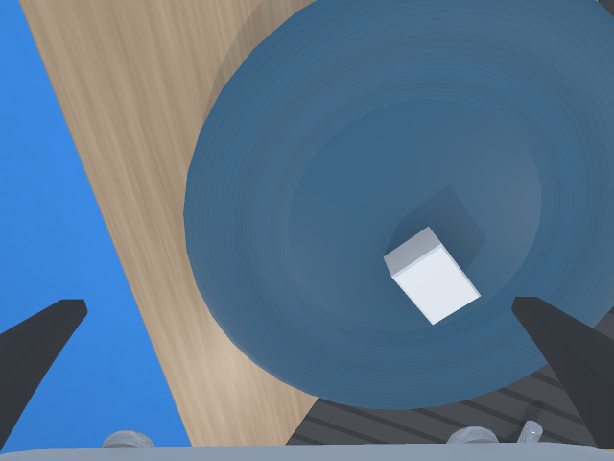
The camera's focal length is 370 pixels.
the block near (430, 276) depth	17 cm
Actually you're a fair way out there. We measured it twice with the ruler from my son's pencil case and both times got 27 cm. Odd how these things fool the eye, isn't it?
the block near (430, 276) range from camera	27 cm
